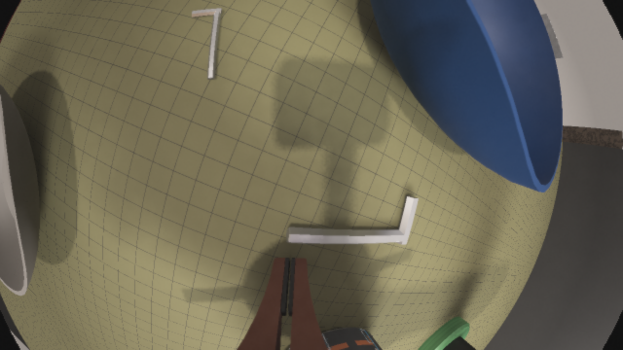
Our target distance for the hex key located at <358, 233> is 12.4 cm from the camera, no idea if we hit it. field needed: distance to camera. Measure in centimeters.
Along the camera's viewing axis, the hex key located at <358, 233> is 10 cm out.
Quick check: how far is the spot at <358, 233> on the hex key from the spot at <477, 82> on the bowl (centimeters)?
The straight-line distance between the spot at <358, 233> on the hex key and the spot at <477, 82> on the bowl is 8.4 cm.
